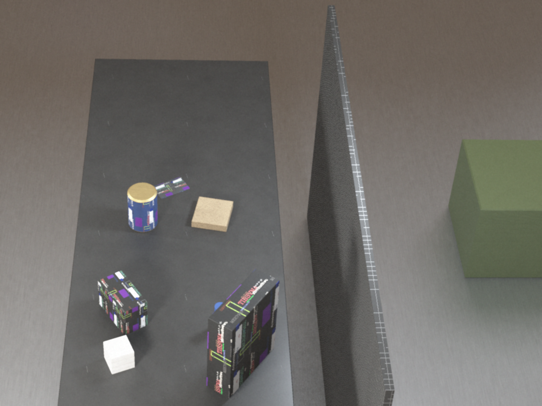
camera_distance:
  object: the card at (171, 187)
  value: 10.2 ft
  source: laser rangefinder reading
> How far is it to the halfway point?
5.1 ft.
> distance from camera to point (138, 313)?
Approx. 8.9 ft.
